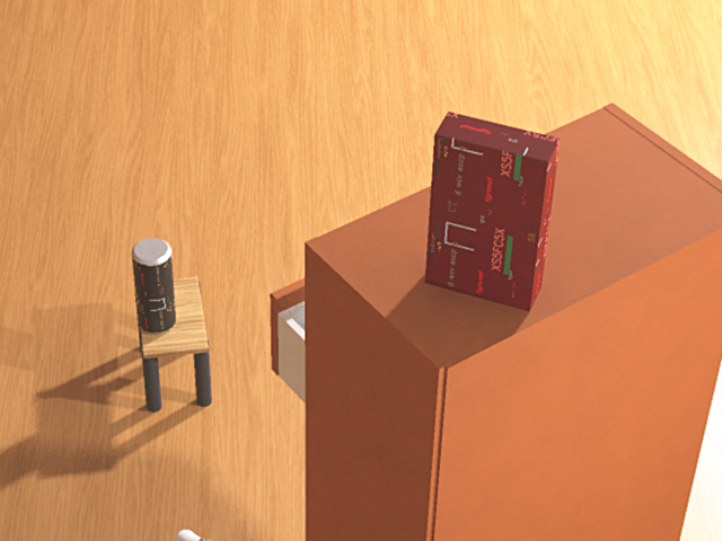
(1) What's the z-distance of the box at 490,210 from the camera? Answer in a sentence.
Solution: The camera is separated from the box at 490,210 by 1.46 meters.
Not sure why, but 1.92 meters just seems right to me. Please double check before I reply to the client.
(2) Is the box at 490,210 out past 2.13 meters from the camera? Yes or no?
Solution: No.
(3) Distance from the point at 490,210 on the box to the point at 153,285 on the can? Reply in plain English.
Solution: Straight-line distance, the point at 153,285 on the can to the point at 490,210 on the box: 0.85 meters.
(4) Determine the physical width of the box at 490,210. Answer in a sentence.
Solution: The box at 490,210 measures 0.11 meters across.
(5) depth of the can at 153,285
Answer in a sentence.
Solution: The range from the camera to the can at 153,285 is 2.23 meters.
